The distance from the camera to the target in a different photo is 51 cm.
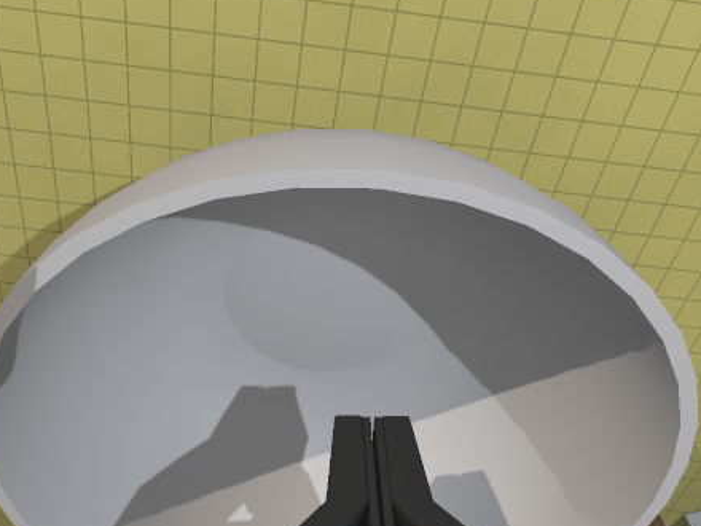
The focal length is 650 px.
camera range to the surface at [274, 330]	17.9 cm
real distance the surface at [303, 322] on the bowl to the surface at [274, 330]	0.9 cm
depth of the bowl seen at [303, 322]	17.8 cm
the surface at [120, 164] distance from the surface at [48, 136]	1.7 cm
